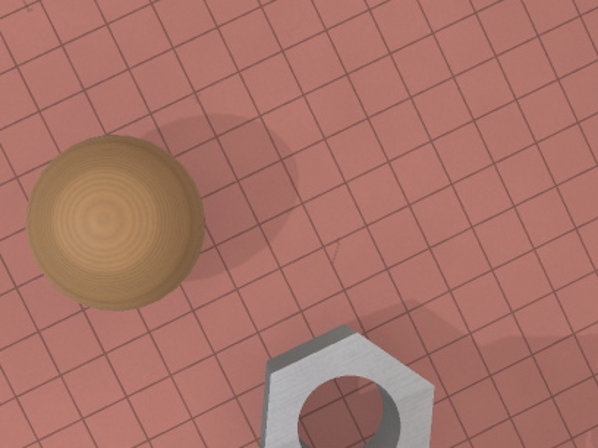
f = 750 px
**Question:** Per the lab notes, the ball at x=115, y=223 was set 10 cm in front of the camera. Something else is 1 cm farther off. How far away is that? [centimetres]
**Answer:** Going by the figure you gave, it's 11 cm.

